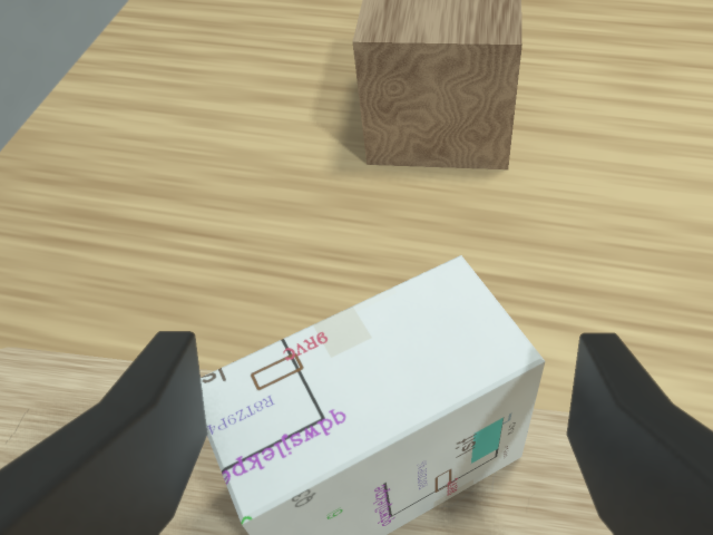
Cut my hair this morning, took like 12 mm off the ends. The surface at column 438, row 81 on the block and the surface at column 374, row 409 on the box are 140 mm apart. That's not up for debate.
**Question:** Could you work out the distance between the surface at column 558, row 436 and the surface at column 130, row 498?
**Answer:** 133 mm

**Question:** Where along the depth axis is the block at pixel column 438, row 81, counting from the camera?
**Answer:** 244 mm

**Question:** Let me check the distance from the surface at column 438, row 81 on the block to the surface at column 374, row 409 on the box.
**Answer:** 140 mm

